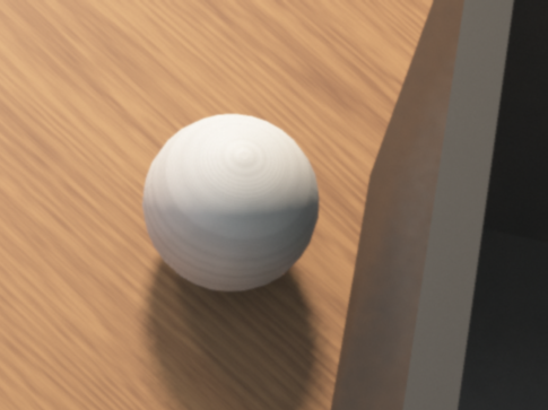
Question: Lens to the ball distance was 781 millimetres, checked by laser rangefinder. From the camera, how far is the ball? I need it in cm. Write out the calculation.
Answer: Distance = 78.1 cm (from the question)
There's nothing to calculate: the depth is 78.1 cm.
